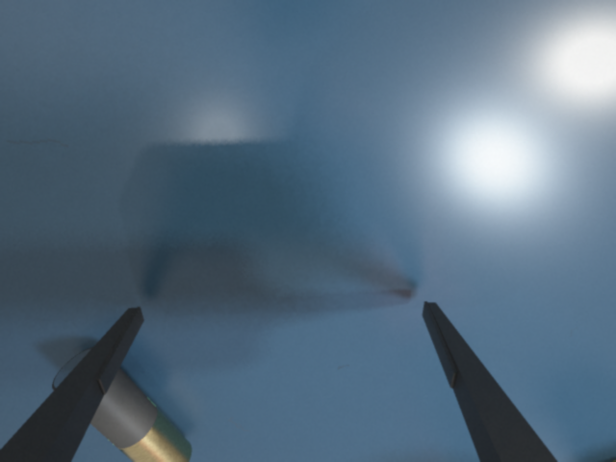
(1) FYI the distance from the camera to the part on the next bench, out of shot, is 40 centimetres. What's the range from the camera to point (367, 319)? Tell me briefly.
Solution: 15.9 centimetres, roughly.
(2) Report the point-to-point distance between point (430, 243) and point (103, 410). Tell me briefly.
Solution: My estimate is 14.1 centimetres.
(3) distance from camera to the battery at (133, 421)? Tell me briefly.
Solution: Approximately 16.1 centimetres.
